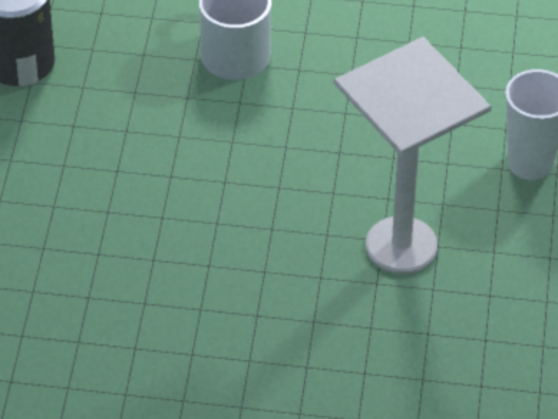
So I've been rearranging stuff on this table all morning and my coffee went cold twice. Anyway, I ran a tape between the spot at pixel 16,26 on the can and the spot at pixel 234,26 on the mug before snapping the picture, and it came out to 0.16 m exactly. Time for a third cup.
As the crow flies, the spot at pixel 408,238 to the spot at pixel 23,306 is 0.27 m.
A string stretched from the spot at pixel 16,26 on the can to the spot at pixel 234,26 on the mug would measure 0.16 m.
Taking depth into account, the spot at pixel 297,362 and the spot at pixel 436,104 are 0.21 m apart.
